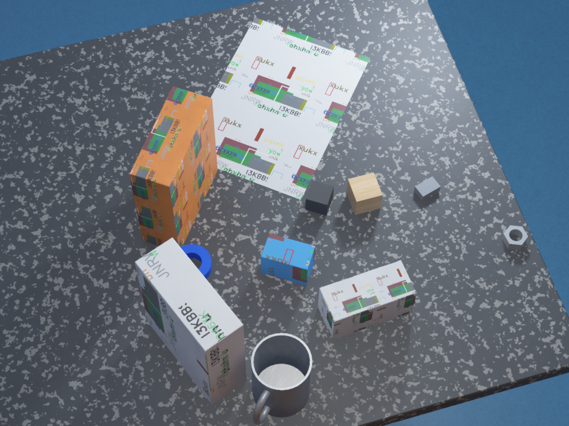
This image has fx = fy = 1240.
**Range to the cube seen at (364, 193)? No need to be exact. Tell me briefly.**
Roughly 1.9 metres from the viewpoint.

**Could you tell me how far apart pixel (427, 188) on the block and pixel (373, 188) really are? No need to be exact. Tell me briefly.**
Roughly 0.1 metres.

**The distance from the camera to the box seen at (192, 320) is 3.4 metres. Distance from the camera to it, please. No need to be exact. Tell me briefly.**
The answer is 3.4 metres.

